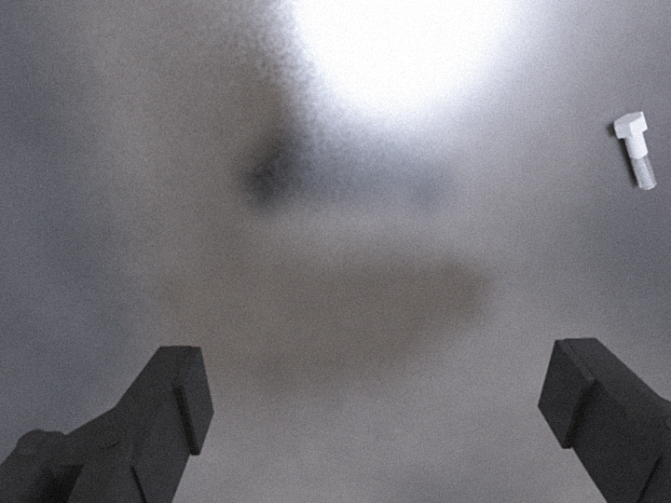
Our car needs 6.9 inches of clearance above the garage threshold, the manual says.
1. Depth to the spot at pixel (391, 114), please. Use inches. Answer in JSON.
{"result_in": 6.2}
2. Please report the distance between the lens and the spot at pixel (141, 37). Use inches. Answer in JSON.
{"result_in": 5.7}
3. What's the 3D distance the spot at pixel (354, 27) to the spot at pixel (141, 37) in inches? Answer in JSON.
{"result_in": 3}
